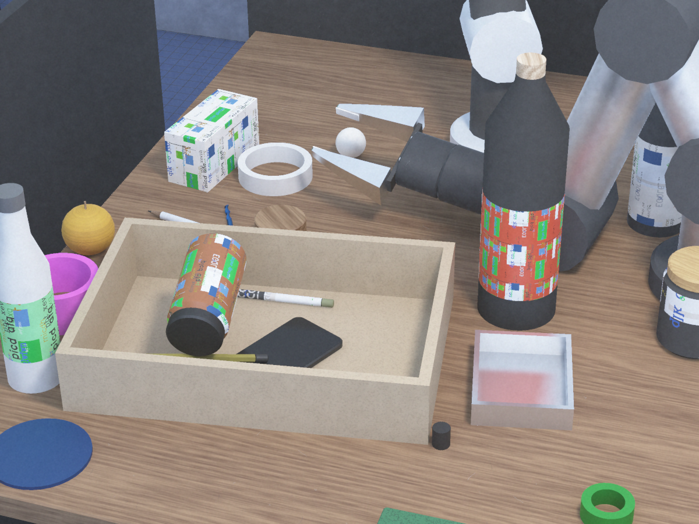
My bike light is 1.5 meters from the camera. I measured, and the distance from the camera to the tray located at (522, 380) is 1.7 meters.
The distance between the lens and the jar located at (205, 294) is 1.7 meters.
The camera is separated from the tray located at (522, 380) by 1.7 meters.
